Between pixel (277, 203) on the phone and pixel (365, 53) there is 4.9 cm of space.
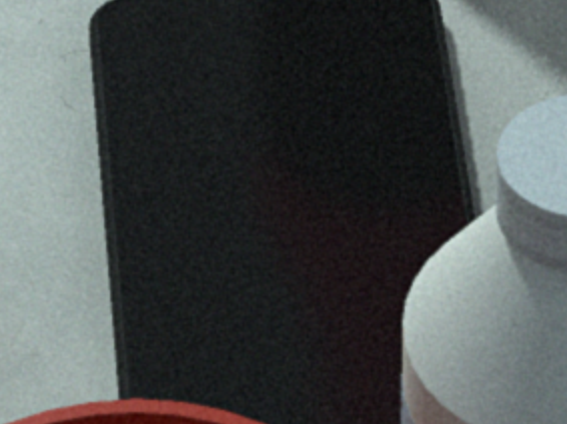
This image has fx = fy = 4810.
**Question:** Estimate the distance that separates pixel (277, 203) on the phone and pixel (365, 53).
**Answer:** A string stretched from pixel (277, 203) on the phone to pixel (365, 53) would measure 4.9 cm.

